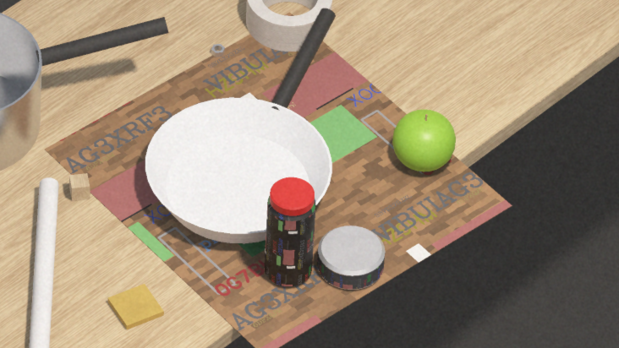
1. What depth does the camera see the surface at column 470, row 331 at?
It's roughly 6.01 m from the lens.
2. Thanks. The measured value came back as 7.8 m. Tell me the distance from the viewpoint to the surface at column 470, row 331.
7.8 m.
